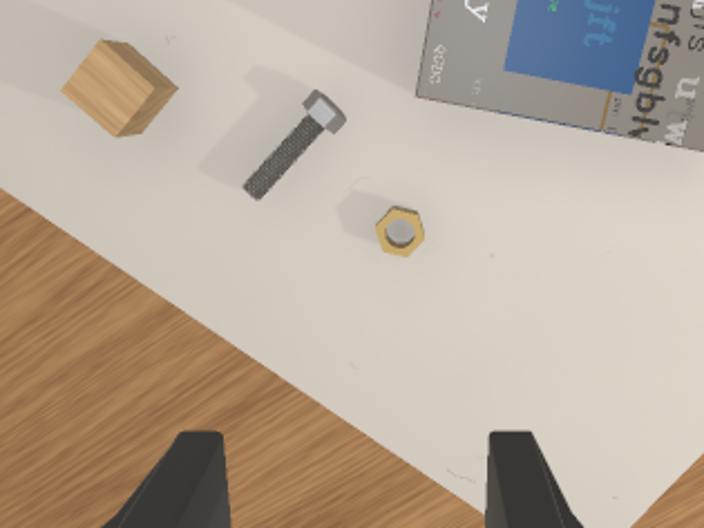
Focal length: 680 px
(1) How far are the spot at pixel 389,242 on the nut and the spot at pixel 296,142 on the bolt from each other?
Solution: Around 58 mm
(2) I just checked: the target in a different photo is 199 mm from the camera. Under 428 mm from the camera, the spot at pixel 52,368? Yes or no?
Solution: Yes
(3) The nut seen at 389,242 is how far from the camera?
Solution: Around 296 mm
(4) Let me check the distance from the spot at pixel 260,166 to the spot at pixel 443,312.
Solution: Around 103 mm
